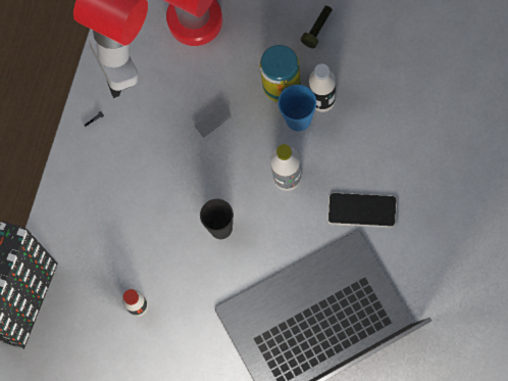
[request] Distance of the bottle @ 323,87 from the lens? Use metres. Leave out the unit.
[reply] 2.62
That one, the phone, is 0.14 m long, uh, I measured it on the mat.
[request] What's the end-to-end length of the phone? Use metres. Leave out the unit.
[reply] 0.14
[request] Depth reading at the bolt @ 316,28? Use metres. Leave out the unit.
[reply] 2.74
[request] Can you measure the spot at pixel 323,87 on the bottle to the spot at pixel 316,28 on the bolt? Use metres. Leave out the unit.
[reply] 0.2
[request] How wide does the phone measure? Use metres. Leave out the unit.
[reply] 0.07
